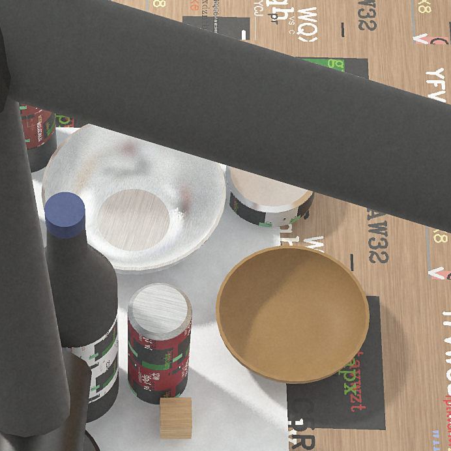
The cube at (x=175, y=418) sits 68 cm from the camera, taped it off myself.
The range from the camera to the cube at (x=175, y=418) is 68 cm.
